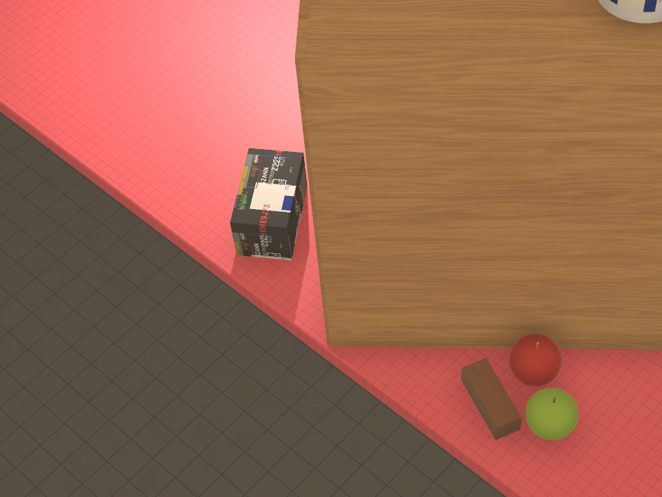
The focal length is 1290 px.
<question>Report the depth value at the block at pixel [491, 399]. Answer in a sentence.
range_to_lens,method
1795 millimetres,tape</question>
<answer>Measured from the camera, the block at pixel [491, 399] is 1795 millimetres away.</answer>
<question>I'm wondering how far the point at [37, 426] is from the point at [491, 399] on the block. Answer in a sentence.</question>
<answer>The segment joining the point at [491, 399] on the block and the point at [37, 426] has a length of 1359 millimetres.</answer>
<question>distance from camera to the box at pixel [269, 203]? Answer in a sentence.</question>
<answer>In camera coordinates, the box at pixel [269, 203] has a depth of 1955 millimetres.</answer>
